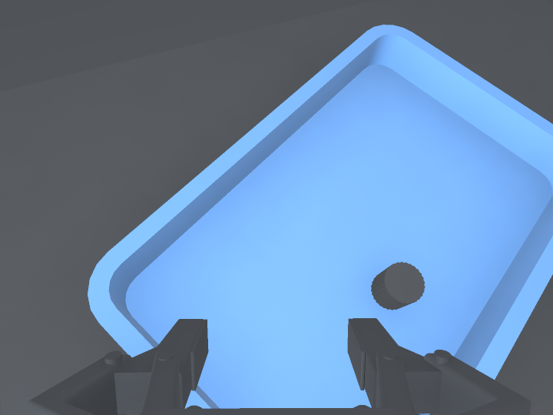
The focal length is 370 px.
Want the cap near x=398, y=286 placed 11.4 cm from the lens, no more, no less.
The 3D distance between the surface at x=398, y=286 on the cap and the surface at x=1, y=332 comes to 16.6 cm.
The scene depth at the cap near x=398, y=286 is 15.6 cm.
